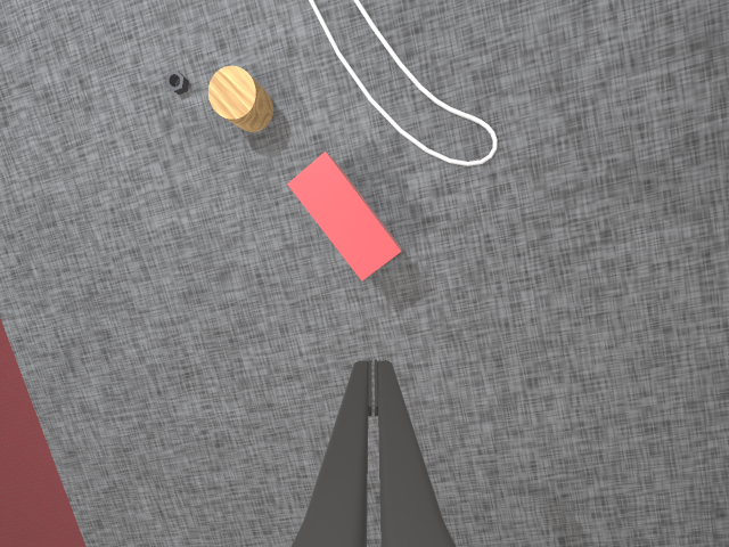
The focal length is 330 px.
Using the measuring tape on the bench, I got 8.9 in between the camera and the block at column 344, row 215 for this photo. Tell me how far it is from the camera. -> 8.9 in
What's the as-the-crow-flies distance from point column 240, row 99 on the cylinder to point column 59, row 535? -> 81 in
